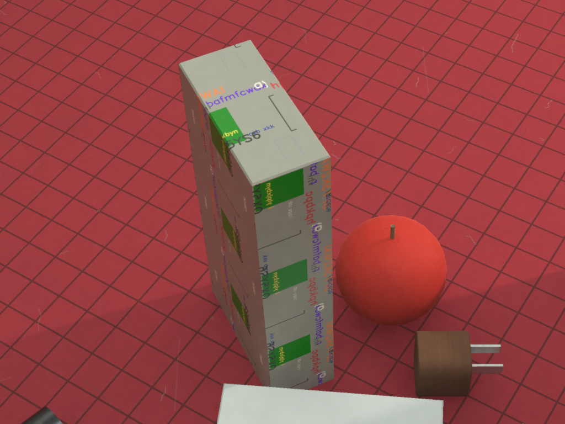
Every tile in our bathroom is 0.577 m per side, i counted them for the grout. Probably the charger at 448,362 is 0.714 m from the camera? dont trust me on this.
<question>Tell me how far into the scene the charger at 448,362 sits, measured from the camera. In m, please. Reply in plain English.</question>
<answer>Somewhere near 0.599 m.</answer>
